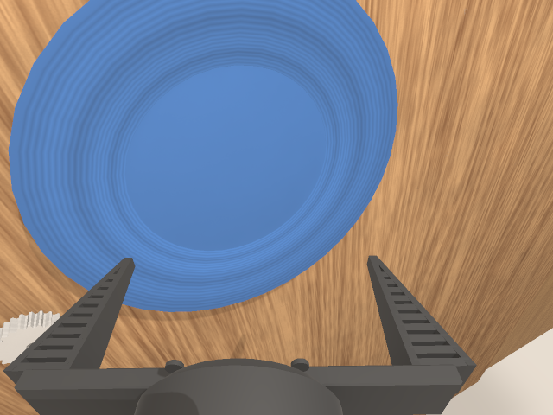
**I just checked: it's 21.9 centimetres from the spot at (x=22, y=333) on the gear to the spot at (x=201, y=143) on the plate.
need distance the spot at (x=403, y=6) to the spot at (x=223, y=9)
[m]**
I get 0.157 meters.

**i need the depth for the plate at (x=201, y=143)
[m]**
Depth: 0.263 meters.

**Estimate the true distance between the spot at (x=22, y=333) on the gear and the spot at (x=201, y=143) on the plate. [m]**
0.219 meters, going by the figure you gave.

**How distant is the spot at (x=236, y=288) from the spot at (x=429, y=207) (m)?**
I get 0.287 meters.

